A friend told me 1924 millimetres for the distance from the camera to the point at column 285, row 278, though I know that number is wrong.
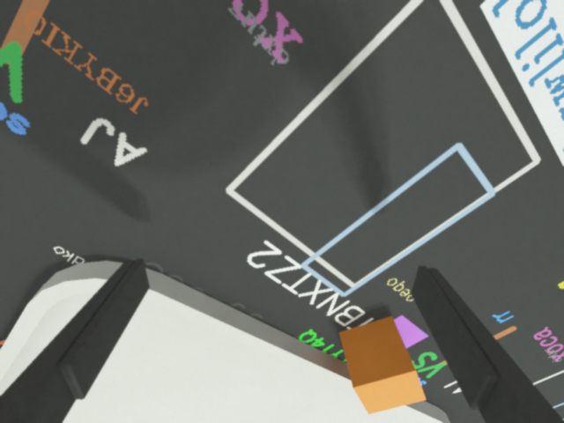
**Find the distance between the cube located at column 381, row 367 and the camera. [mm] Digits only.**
140

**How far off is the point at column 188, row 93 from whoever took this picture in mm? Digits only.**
94

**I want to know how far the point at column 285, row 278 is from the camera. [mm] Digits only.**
138

